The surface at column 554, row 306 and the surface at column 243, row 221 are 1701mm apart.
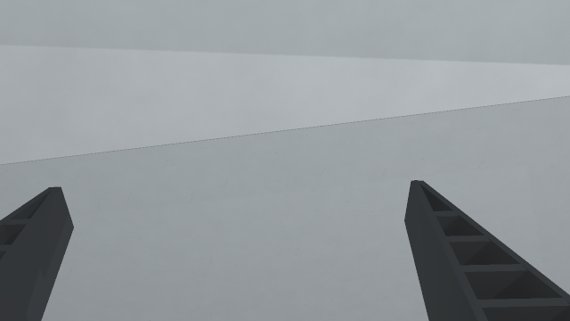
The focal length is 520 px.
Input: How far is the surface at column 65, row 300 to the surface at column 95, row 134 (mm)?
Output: 1758mm
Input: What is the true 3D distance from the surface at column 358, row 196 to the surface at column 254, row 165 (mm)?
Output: 368mm
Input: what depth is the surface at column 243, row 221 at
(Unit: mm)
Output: 1776mm
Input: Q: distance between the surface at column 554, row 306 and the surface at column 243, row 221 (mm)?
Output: 1701mm
